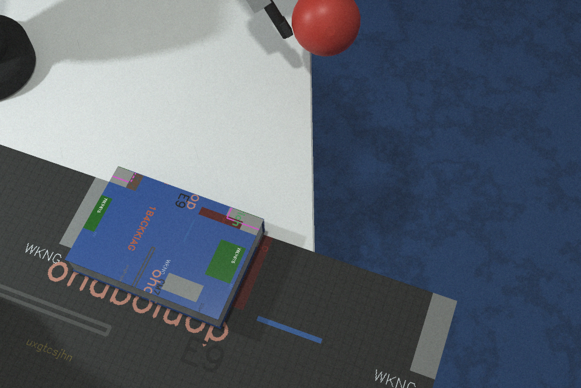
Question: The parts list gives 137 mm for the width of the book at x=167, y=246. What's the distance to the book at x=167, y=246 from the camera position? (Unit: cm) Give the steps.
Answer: Physical span ~ 13.7 cm (given)
Edges: (144, 298), (186, 191)
Span in the image = sqrt((186 - 144)**2 + (298 - 191)**2) = 115 px
Focal length ~ 760 px
Depth = focal length * physical span / span in the image = 760 * 13.7 / 115 = 90.5 cm
